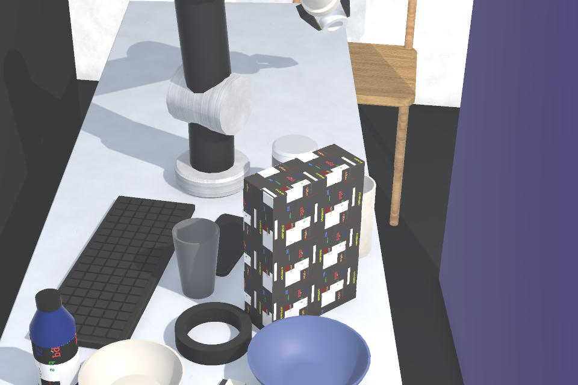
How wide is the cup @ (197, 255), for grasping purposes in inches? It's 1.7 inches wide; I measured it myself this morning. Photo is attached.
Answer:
1.7 inches.
